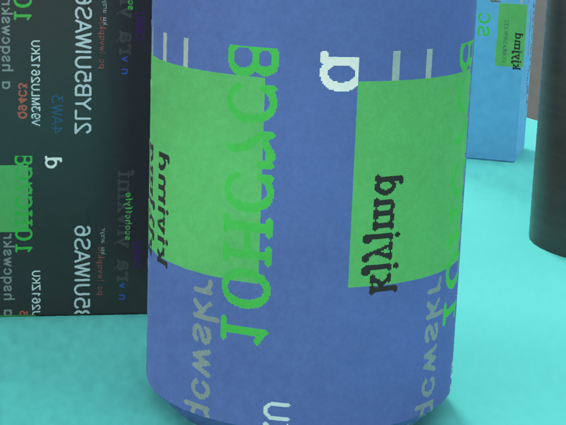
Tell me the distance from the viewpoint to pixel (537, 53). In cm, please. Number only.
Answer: 205
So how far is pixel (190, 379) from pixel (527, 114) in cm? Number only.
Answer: 178
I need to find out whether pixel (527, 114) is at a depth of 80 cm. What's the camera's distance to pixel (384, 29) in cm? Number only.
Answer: 31
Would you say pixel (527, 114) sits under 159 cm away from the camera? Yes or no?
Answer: No
